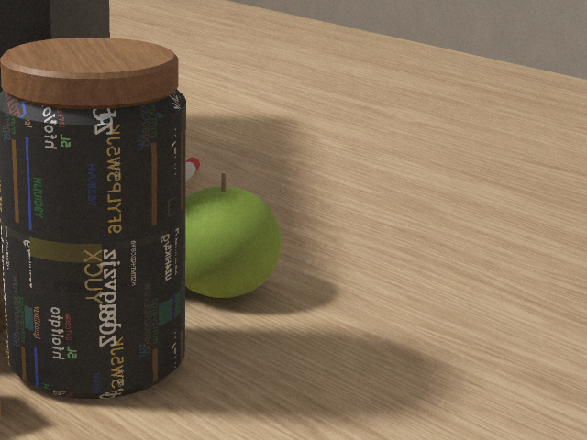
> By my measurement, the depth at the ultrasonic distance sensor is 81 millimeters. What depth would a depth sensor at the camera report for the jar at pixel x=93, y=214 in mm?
506 millimeters
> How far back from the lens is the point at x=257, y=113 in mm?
1012 millimeters
